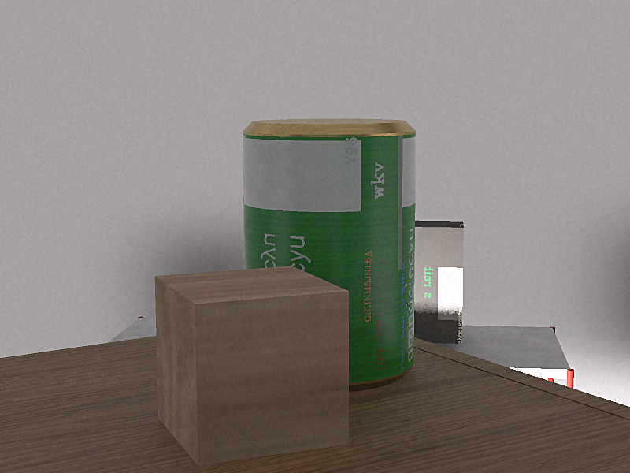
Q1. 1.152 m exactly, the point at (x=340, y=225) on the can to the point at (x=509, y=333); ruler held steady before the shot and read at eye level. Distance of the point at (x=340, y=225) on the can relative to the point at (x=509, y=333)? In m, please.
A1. 1.152

